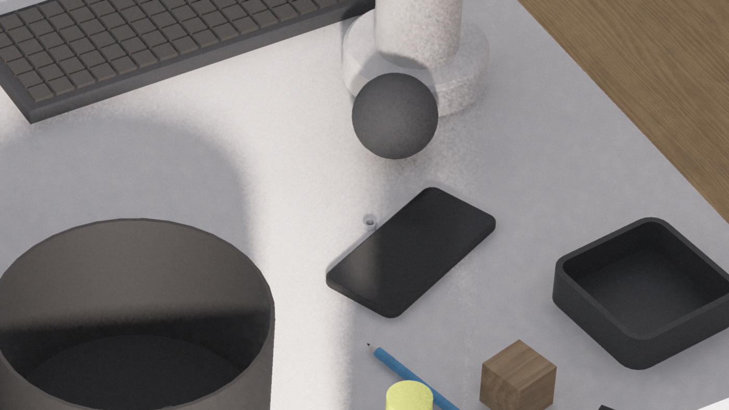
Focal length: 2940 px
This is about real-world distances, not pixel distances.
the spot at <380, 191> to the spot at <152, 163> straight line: 0.18 meters
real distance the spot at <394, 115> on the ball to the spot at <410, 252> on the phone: 0.12 meters
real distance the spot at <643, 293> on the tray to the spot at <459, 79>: 0.26 meters
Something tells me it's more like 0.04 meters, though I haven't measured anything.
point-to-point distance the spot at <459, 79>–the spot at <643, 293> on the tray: 0.26 meters
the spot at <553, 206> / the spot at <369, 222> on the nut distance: 0.15 meters
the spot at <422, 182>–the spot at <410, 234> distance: 0.07 meters
